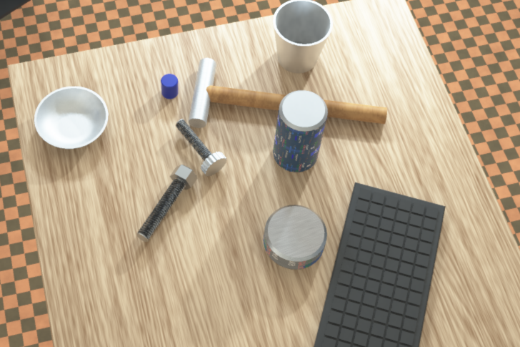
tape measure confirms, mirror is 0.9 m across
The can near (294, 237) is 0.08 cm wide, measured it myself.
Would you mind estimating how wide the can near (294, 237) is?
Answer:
I think there's been a mix-up: it looks like 0.08 m, not 0.08 cm.
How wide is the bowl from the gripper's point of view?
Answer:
approximately 0.11 m
